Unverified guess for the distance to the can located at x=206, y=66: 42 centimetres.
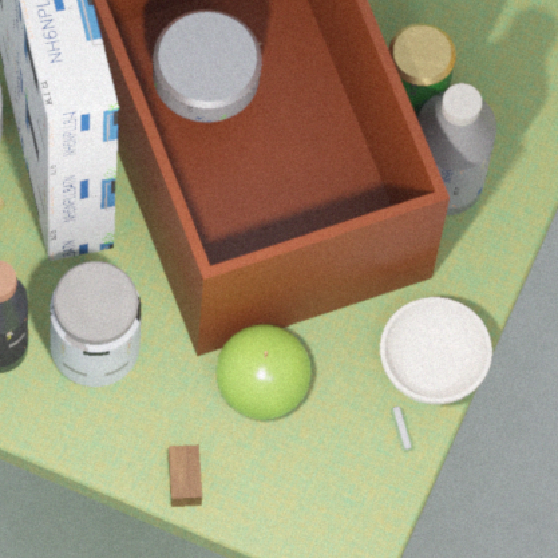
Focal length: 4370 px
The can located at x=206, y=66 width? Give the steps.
Distance from the camera ≈ 341.9 cm
Opposite edges: (153, 65), (260, 65)
Size in the image = 260 − 153 = 107 px
Actual size = distance from the camera × size in the image / focal length = 341.9 × 107 / 4370 = 8.4 cm
